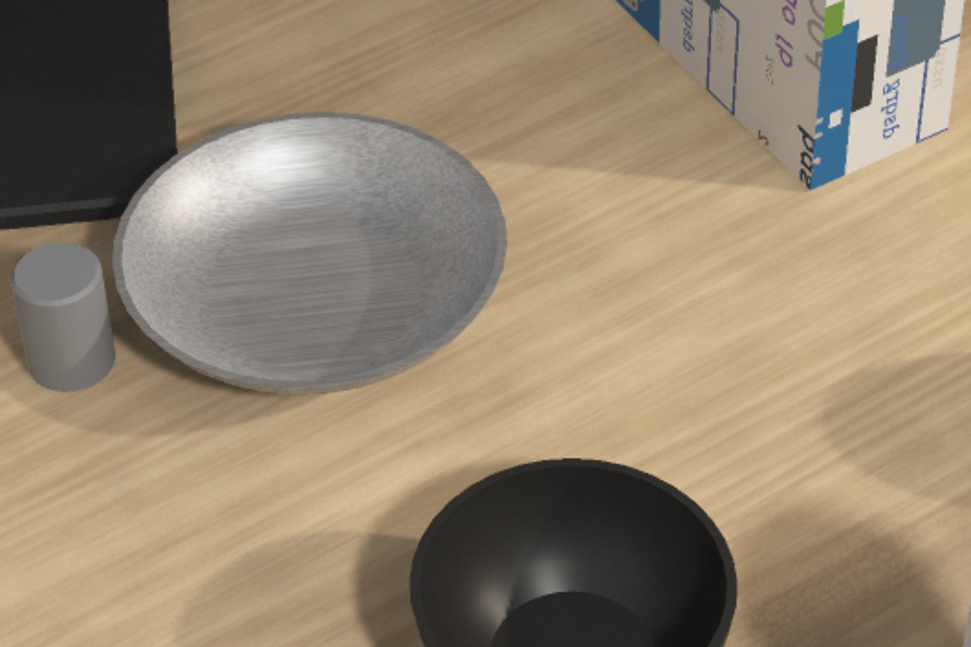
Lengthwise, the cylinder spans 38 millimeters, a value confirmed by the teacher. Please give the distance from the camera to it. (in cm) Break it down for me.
Actual size: about 3.8 cm (given)
Opposite edges: (50, 245), (77, 389)
Size in the image = sqrt((77 - 50)^2 + (389 - 245)^2) = 147 px
Focal length: about 2740 px
Depth = focal length * actual size / size in the image = 2740 * 3.8 / 147 = 70.8 cm
